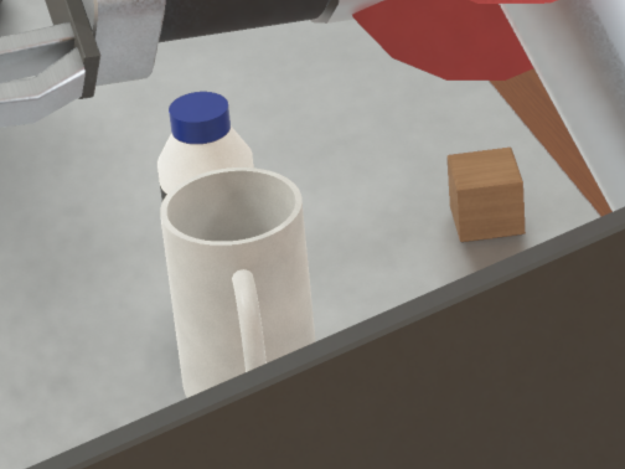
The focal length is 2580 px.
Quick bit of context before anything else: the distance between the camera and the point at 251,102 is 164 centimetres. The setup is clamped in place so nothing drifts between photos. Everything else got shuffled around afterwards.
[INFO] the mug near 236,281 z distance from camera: 130 centimetres.
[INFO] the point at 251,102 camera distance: 164 centimetres.
